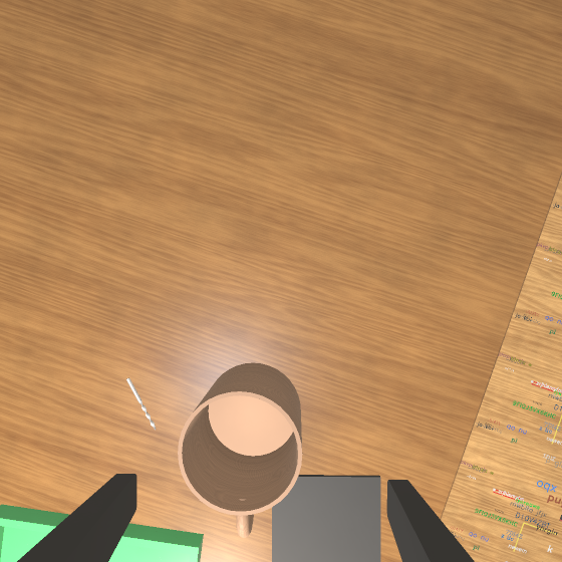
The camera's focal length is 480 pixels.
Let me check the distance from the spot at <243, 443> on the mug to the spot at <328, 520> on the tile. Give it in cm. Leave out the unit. 10.8
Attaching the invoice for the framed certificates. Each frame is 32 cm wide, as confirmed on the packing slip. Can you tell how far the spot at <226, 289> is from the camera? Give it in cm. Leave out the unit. 45
